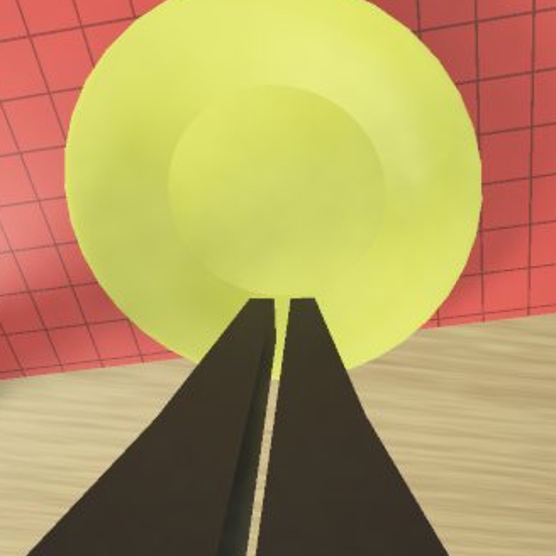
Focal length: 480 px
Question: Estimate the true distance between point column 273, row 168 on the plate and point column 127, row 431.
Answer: 203 mm.

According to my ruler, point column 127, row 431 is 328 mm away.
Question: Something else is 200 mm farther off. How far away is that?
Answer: 528 mm.

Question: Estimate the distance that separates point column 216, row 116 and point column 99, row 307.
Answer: 133 mm.

